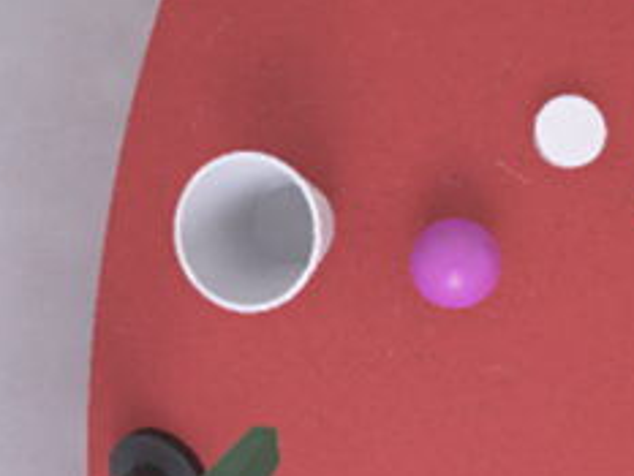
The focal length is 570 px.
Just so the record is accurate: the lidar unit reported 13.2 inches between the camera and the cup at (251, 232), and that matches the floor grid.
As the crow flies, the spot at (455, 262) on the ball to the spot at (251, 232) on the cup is 4.9 inches.
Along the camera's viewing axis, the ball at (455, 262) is 10.6 inches out.
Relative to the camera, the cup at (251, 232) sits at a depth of 13.2 inches.
